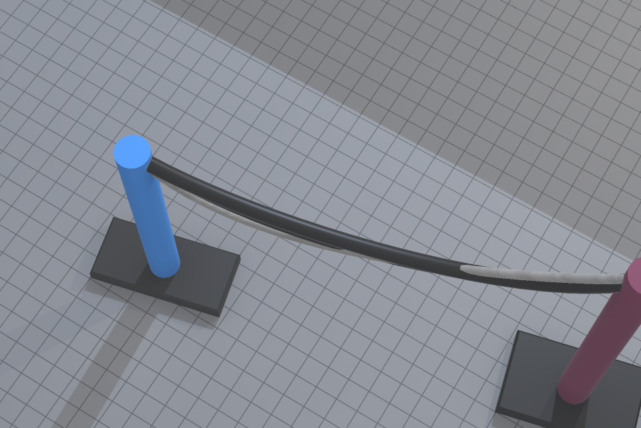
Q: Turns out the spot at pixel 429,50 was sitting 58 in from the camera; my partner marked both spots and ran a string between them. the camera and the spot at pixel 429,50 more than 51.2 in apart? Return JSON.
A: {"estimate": true}
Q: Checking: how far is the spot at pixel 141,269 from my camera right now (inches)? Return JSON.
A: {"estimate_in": 53}
